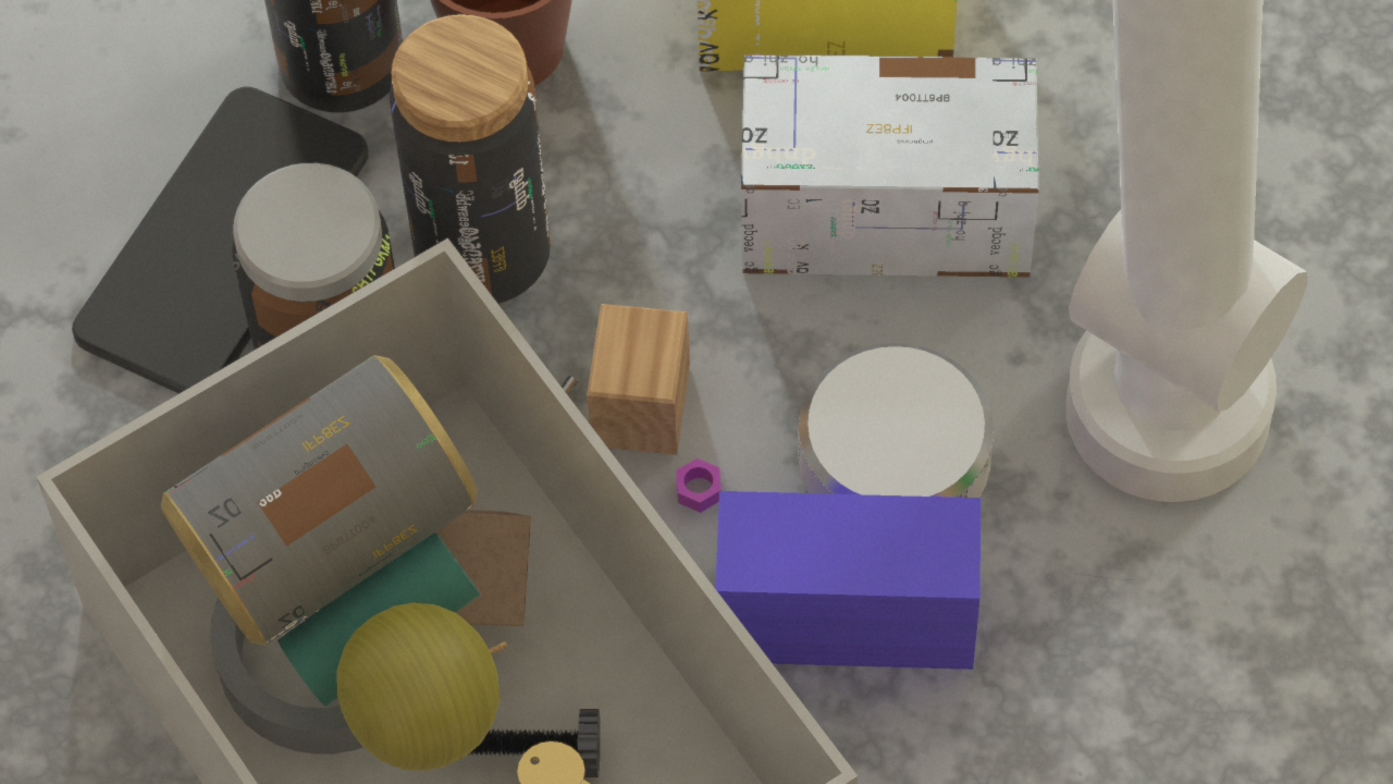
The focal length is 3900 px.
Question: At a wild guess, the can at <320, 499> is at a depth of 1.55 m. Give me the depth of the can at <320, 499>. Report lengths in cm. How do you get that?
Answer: Real span ≈ 7.3 cm
Endpoints: (271, 423), (371, 574)
Span in the image = √((371 − 271)² + (574 − 423)²) = 181 px
Depth = focal length × real span / span in the image = 3900 × 7.3 / 181 = 157.3 cm
